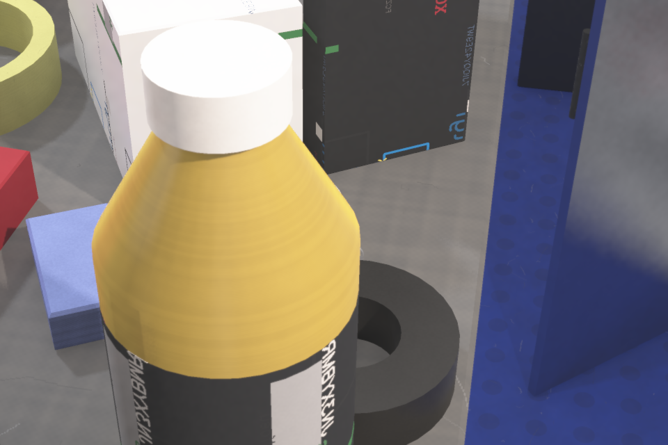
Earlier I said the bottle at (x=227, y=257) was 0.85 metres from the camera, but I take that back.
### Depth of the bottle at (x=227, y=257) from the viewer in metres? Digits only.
0.23

